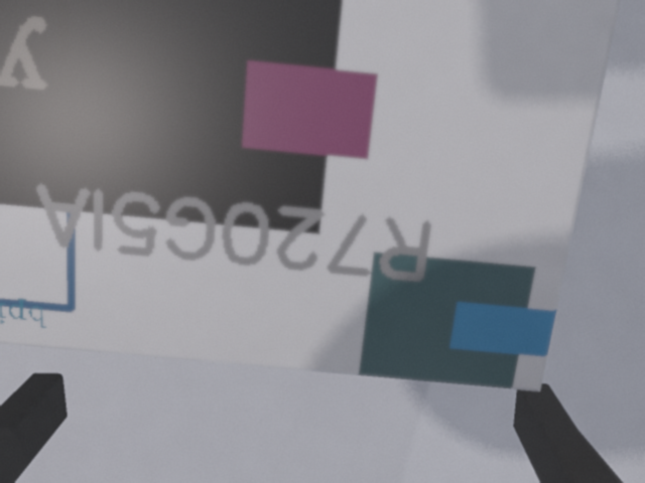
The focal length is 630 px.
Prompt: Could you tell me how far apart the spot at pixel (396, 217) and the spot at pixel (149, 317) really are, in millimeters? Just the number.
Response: 39

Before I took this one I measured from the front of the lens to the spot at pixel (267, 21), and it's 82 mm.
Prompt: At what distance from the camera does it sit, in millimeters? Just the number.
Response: 82

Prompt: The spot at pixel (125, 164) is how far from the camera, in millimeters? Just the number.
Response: 87

